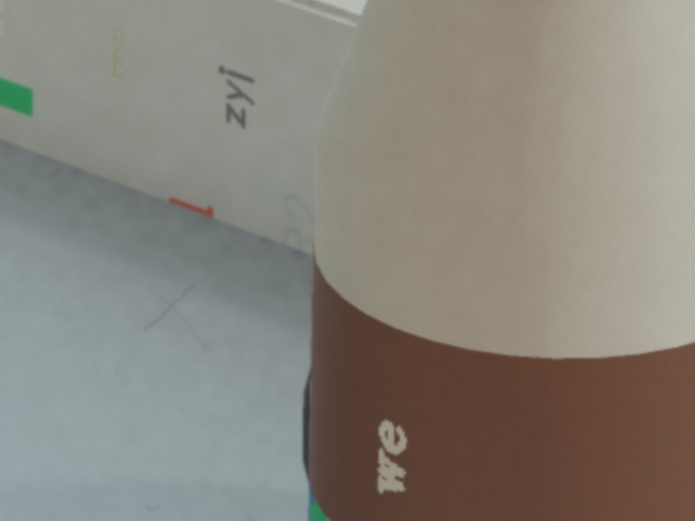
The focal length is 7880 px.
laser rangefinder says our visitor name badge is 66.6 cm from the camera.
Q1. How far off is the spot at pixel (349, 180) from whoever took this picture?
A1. 68.2 cm.

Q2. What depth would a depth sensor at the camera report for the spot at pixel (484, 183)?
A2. 67.4 cm.

